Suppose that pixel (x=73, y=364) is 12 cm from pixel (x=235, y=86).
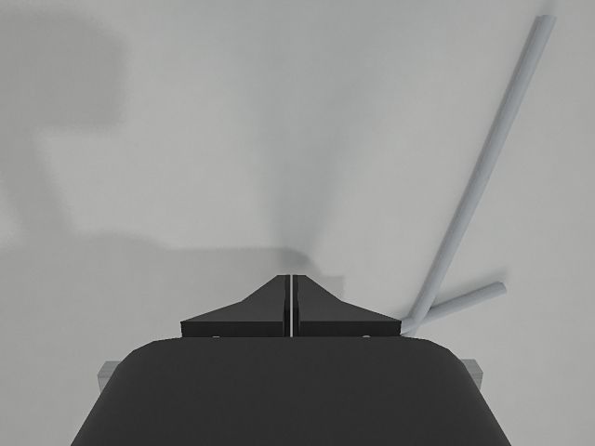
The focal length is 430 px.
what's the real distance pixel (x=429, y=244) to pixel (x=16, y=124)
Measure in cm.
14.1
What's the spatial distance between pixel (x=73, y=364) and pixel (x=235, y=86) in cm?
12
